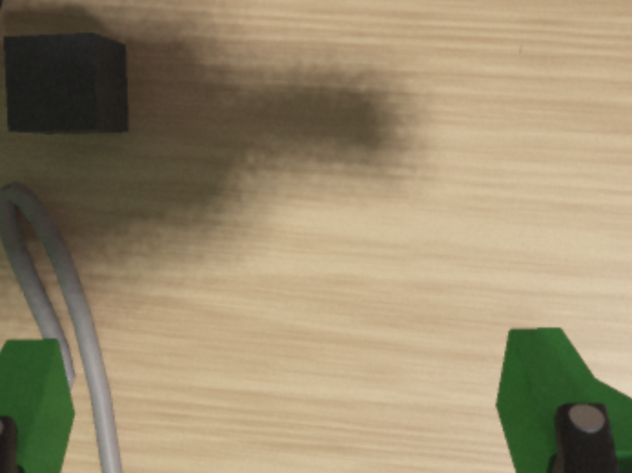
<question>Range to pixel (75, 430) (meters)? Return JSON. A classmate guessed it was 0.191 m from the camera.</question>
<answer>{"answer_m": 0.262}</answer>
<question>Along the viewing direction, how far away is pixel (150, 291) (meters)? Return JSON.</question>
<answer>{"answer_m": 0.255}</answer>
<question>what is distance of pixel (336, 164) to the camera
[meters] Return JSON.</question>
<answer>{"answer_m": 0.245}</answer>
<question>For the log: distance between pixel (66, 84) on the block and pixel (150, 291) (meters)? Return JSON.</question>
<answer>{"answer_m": 0.065}</answer>
